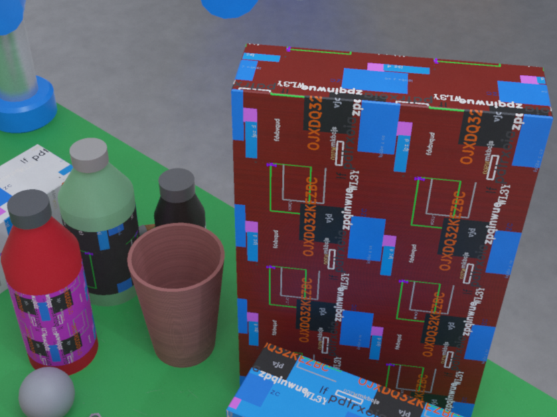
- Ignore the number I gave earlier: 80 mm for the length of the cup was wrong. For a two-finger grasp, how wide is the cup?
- 66 mm
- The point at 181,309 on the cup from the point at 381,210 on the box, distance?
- 197 mm
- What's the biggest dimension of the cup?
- 120 mm
